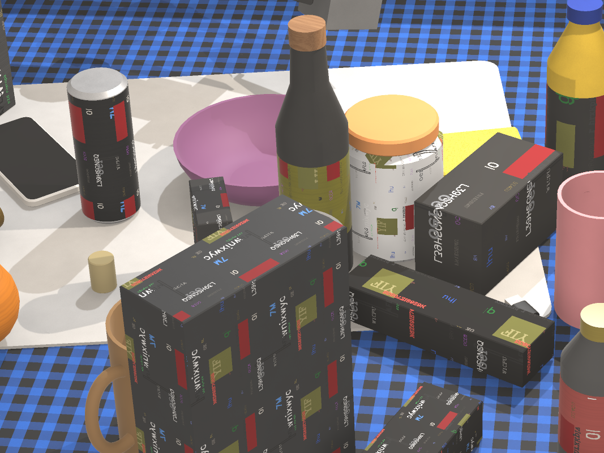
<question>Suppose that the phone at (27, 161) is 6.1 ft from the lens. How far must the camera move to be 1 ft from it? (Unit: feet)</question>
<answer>5.1</answer>
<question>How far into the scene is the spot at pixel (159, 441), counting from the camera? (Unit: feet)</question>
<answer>4.6</answer>
